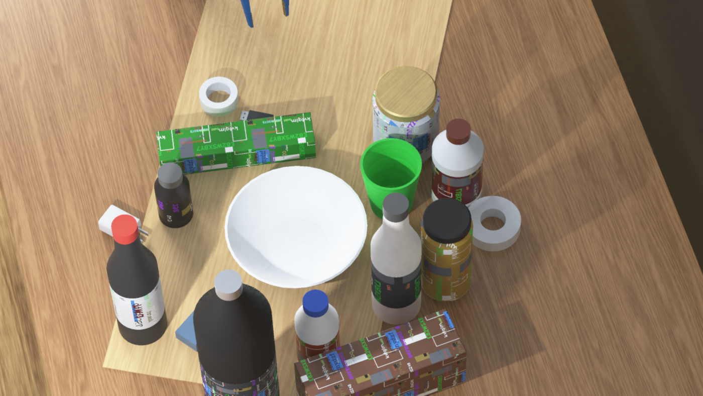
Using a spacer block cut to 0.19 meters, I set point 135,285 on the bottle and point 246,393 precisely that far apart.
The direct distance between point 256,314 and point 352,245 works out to 0.34 meters.
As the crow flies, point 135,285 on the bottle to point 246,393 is 0.19 meters.
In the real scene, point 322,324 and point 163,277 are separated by 0.27 meters, point to point.
